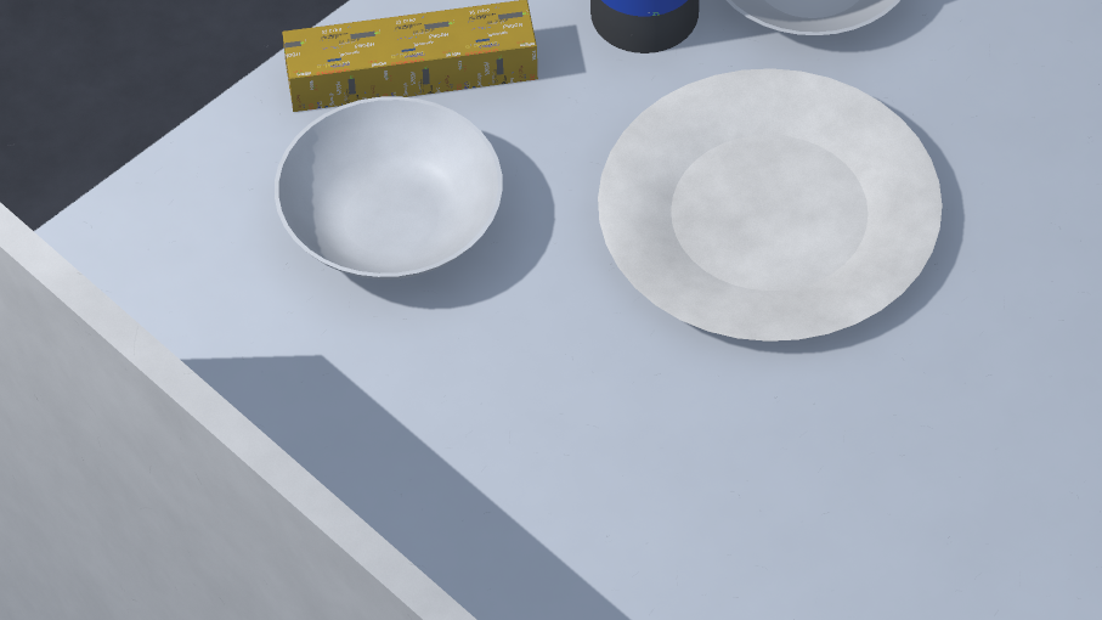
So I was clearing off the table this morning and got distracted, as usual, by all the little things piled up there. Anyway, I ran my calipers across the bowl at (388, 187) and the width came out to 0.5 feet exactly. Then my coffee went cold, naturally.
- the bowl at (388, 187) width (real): 0.5 feet
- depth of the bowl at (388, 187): 10 feet
